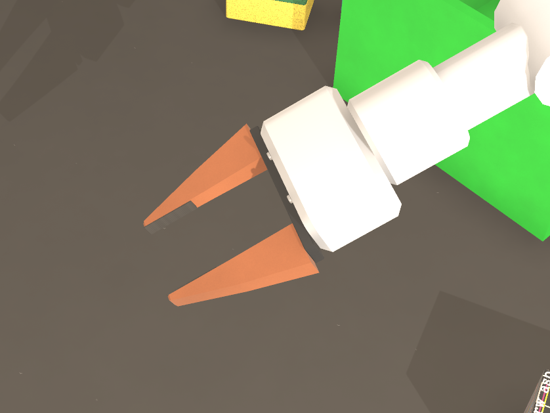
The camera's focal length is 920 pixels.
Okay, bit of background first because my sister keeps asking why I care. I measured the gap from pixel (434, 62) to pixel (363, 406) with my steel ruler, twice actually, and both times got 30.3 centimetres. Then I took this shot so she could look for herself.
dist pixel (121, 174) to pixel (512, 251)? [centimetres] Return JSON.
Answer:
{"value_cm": 35.7}
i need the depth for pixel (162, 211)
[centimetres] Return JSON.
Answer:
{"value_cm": 56}
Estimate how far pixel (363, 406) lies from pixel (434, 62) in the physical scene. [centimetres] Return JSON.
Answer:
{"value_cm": 30.3}
